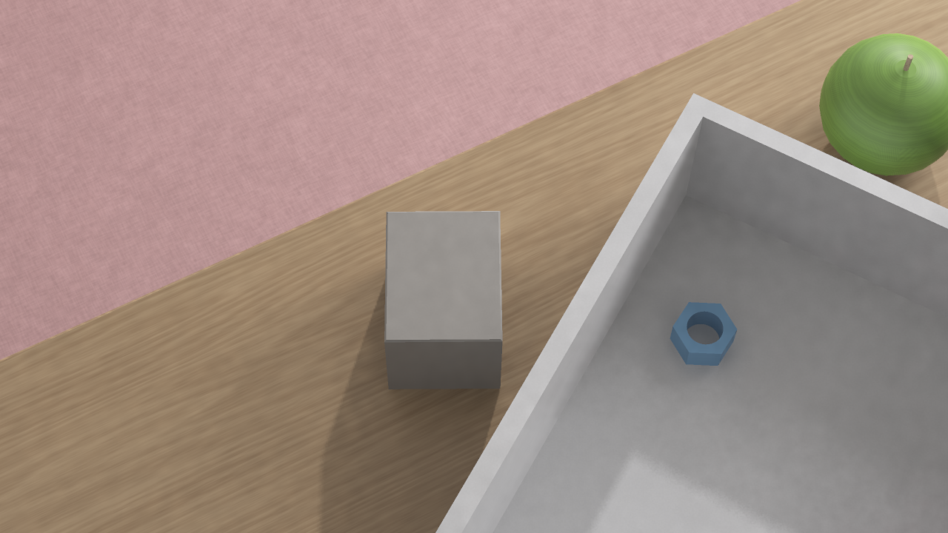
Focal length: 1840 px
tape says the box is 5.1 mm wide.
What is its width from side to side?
Roughly 5.1 cm. The 5.1 mm figure must have the wrong number or unit.
